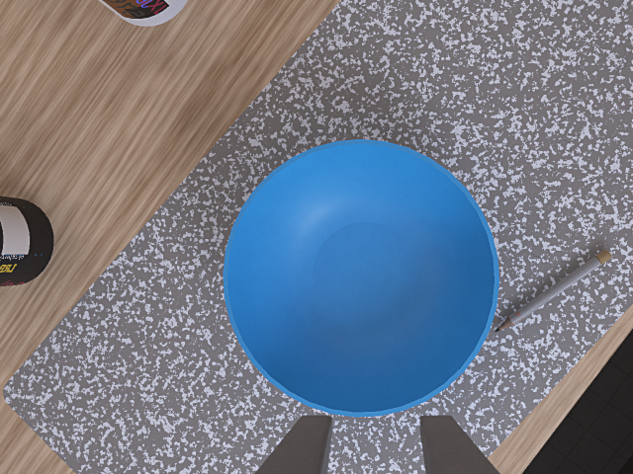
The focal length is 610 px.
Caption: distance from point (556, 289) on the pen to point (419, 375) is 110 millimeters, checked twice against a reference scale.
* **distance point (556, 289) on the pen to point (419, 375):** 110 millimeters
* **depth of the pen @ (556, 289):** 406 millimeters
